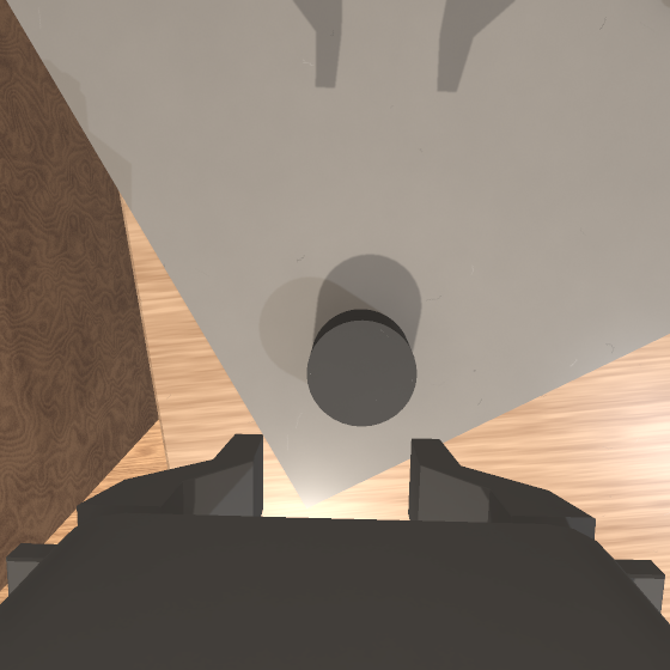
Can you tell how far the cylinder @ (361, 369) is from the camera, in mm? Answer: about 272 mm
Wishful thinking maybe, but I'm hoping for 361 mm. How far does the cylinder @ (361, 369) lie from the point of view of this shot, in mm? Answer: about 272 mm
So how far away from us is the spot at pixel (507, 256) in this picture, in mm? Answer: about 290 mm
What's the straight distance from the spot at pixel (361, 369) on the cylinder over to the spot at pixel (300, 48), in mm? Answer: about 150 mm
